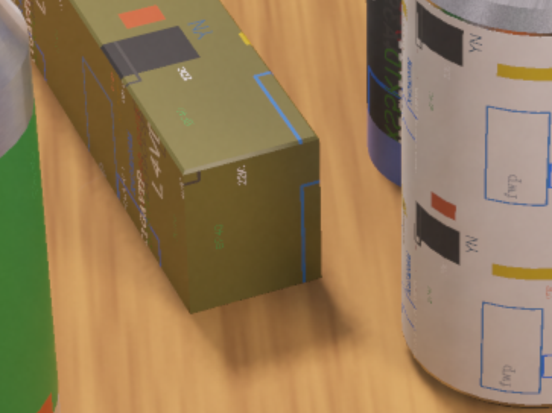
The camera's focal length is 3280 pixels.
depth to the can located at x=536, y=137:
77 centimeters
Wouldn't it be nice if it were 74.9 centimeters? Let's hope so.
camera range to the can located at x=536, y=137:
77 centimeters
